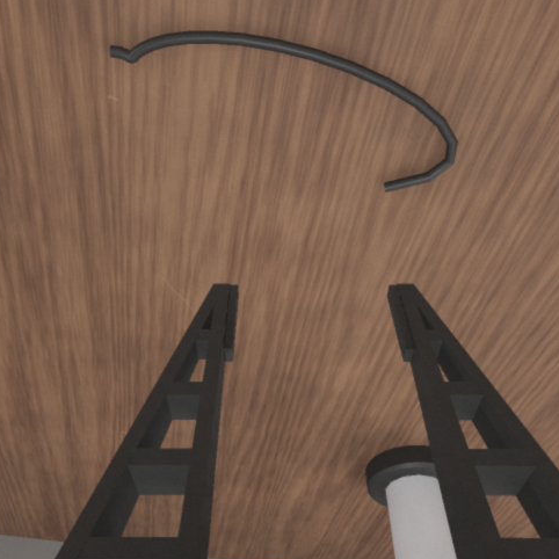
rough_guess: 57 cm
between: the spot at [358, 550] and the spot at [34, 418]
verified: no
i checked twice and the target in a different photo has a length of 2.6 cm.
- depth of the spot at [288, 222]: 31 cm
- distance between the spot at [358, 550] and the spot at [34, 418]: 42 cm
